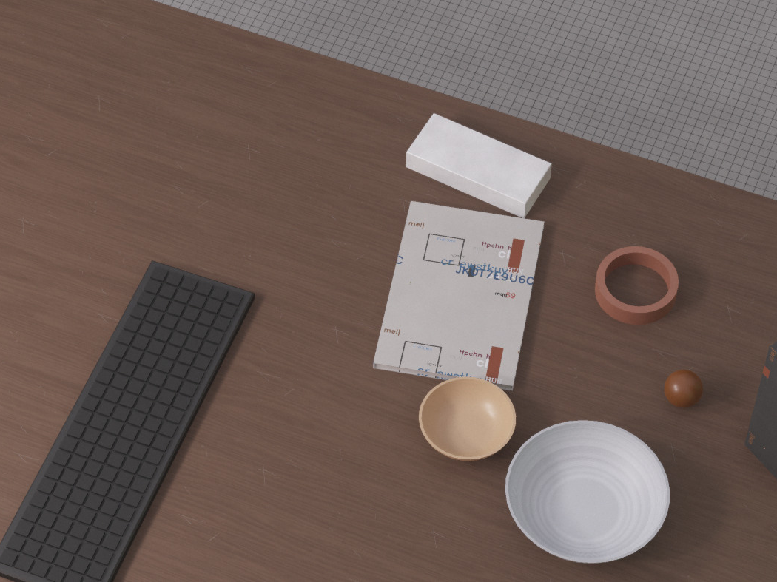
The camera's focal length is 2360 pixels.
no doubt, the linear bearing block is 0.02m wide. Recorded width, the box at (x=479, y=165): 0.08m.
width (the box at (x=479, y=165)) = 0.08m
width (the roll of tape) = 0.1m
